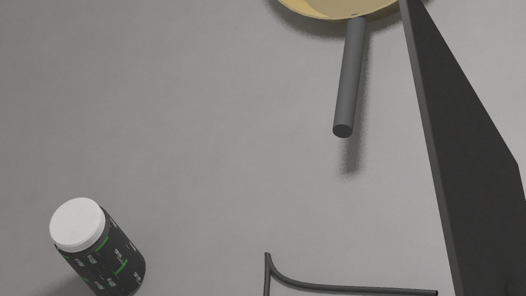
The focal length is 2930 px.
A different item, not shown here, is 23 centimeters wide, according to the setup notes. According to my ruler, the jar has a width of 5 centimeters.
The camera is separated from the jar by 237 centimeters.
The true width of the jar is 5 centimeters.
